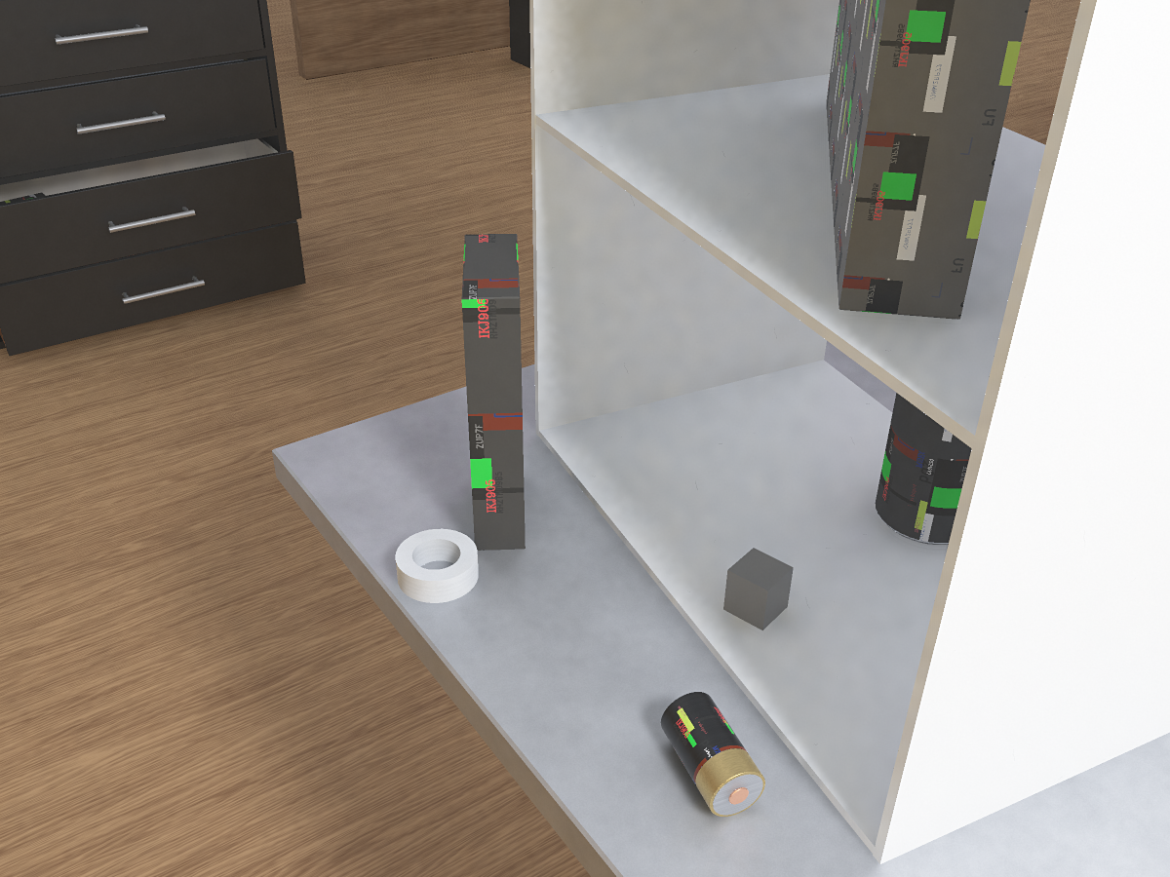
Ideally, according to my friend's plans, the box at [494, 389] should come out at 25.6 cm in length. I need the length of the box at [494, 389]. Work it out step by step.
Depth ≈ 76.7 cm
Edge pixels: (489, 233), (496, 548)
Size in pixels = √((496 − 489)² + (548 − 233)²) = 315 px
Focal length ≈ 1140 px
Real size = depth × size in pixels ÷ focal length = 76.7 × 315 ÷ 1140 = 21.2 cm
